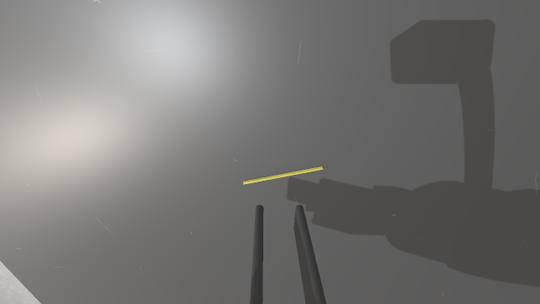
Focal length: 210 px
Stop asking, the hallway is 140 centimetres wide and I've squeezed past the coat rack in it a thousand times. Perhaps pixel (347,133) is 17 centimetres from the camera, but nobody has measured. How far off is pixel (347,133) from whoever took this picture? 16 centimetres.
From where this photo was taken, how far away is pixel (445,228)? 19.5 centimetres.
